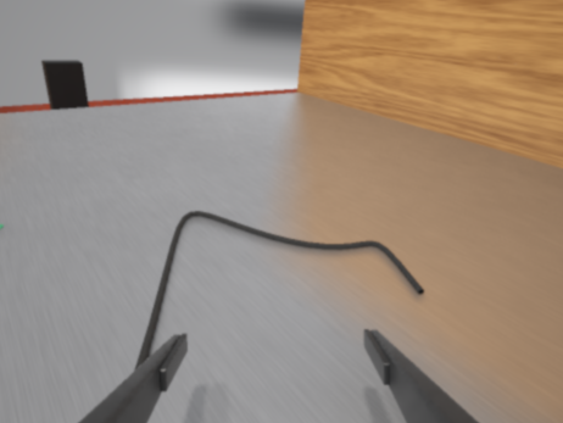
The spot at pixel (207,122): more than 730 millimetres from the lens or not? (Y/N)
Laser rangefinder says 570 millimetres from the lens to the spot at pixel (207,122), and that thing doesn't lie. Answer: N
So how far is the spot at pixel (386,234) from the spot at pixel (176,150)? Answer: About 274 millimetres
